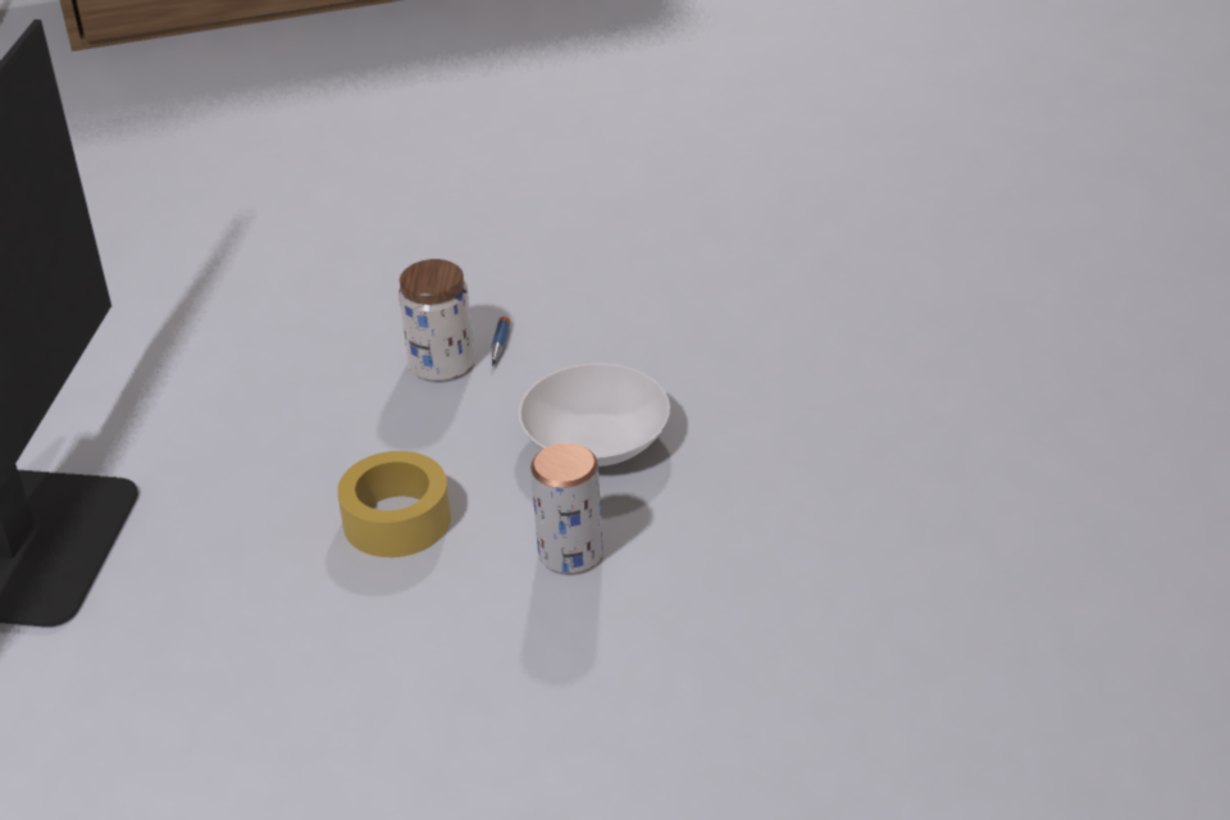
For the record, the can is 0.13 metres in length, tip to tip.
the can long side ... 0.13 metres
